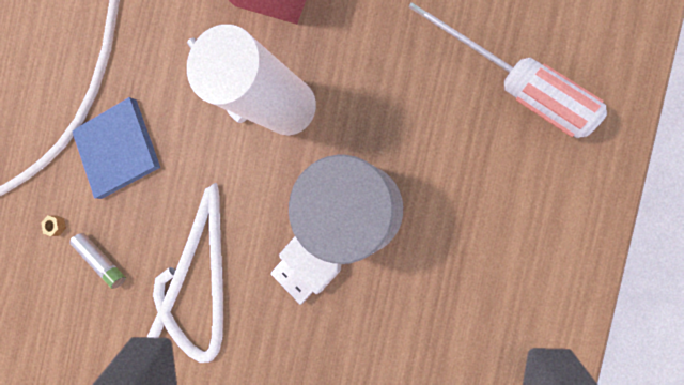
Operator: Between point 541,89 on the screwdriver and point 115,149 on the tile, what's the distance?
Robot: Around 10 inches
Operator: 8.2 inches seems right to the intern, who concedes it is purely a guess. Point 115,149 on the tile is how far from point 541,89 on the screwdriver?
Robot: Around 10 inches
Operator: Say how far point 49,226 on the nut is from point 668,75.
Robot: Around 14.9 inches
